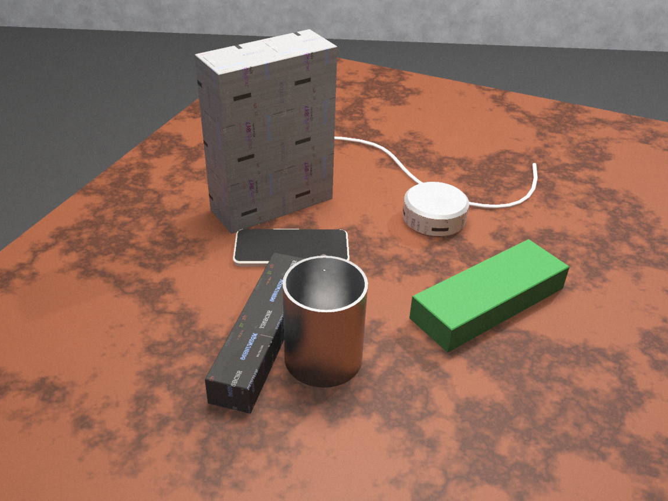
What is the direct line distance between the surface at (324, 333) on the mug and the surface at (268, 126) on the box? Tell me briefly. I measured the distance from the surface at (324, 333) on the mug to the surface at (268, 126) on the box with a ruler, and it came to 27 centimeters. From what you told me, 27 centimeters.
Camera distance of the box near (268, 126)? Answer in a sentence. That's 76 centimeters.
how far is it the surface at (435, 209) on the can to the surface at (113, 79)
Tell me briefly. Straight line: 205 centimeters.
